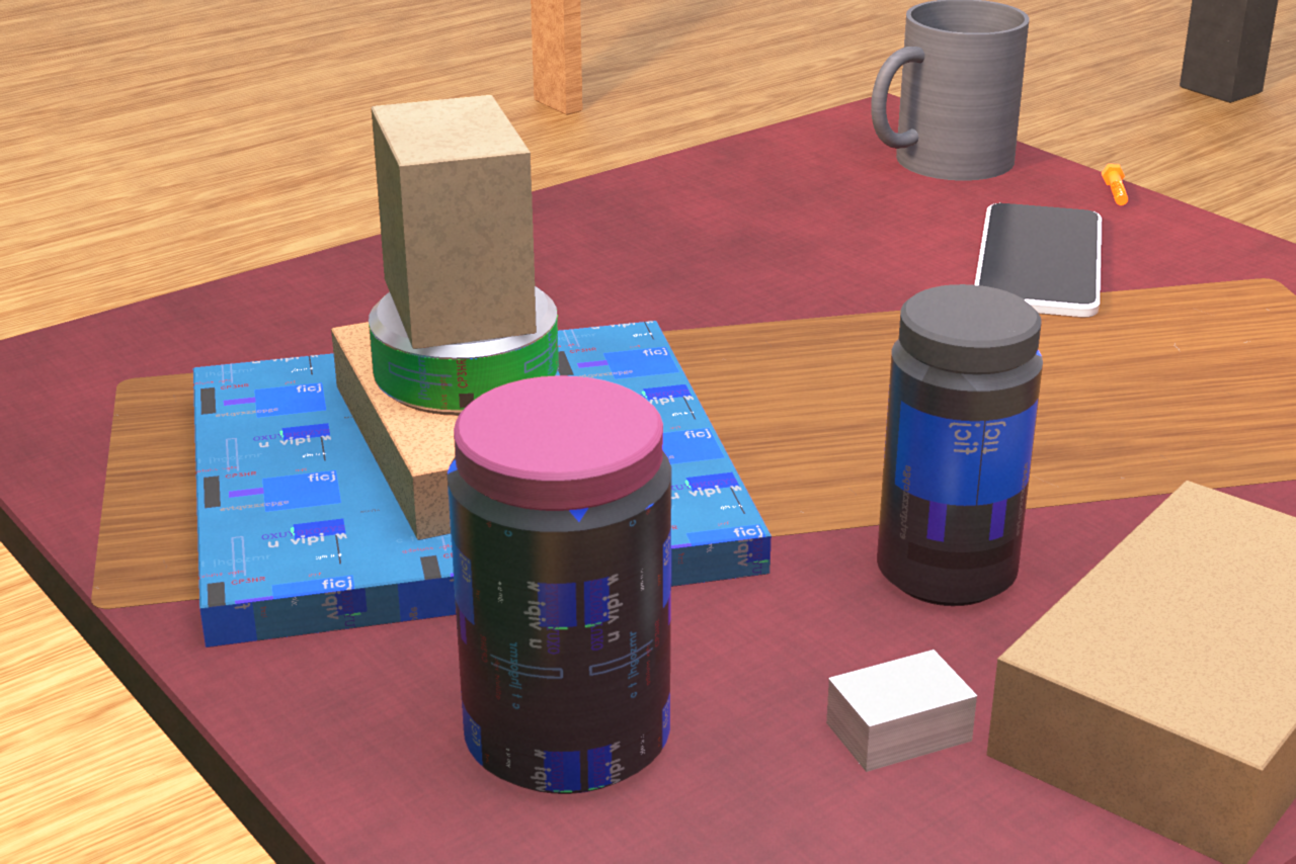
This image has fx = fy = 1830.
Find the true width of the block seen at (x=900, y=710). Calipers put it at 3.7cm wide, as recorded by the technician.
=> 3.7cm
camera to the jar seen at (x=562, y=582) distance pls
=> 61.7cm
